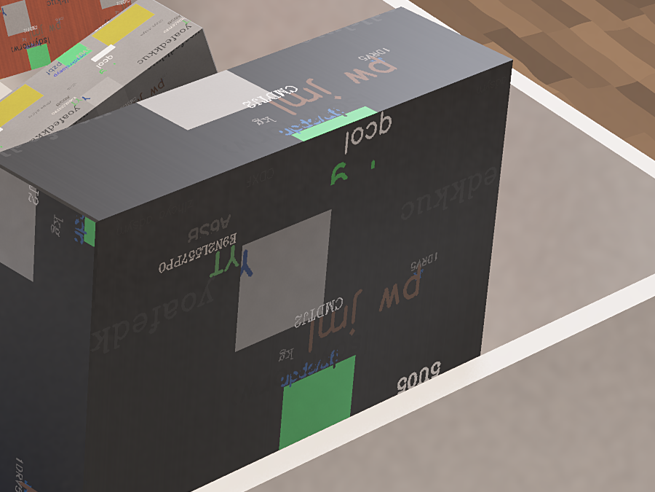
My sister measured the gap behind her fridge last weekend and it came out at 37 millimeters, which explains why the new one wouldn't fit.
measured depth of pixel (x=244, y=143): 1206 millimeters.
